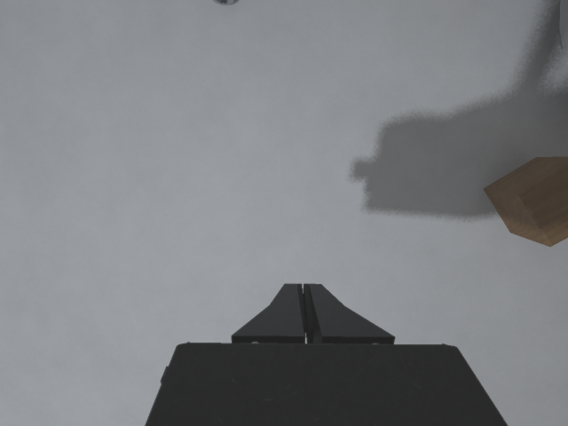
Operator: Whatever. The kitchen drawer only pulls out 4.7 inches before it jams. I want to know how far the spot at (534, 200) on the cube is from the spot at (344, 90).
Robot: approx. 5.3 inches
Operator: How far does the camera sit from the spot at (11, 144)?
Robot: approx. 9.4 inches
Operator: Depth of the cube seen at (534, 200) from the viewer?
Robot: approx. 6.6 inches
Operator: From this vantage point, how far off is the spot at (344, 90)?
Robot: approx. 8.1 inches
